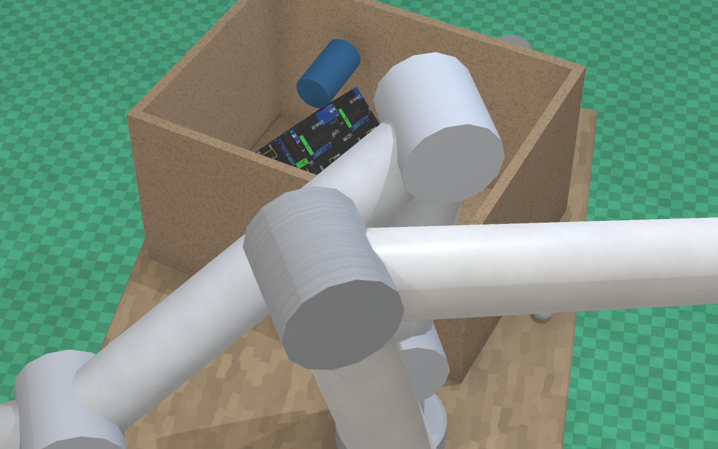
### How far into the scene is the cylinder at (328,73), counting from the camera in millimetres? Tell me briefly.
1647mm, roughly.

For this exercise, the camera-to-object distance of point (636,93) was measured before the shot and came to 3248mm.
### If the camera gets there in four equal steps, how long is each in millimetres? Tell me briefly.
That comes to 812mm.

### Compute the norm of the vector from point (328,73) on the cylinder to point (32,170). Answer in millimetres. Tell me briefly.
1455mm

